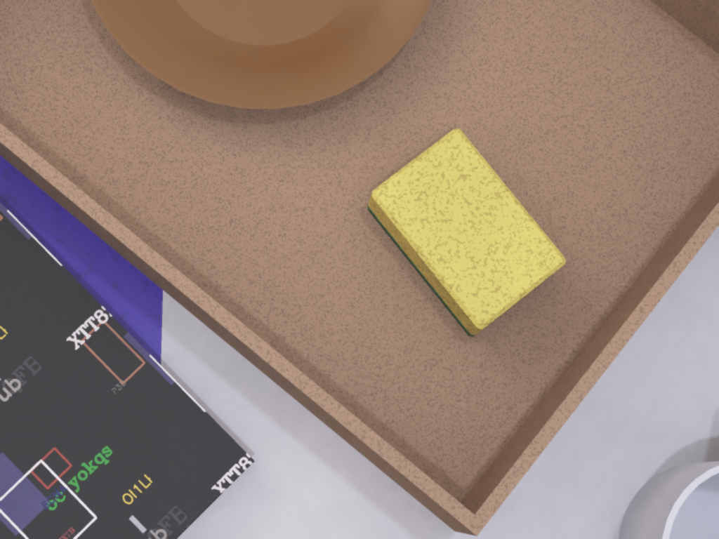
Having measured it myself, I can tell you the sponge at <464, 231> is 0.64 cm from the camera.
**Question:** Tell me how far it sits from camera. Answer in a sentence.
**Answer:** I think there's been a mix-up: it looks like 0.643 m, not 0.64 cm.

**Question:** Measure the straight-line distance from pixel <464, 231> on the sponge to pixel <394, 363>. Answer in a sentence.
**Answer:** They're about 0.079 m apart.

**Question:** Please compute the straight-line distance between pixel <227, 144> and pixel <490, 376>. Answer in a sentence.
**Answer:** It's about 0.184 m.

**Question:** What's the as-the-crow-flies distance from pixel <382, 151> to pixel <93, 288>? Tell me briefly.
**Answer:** Somewhere around 0.168 m.

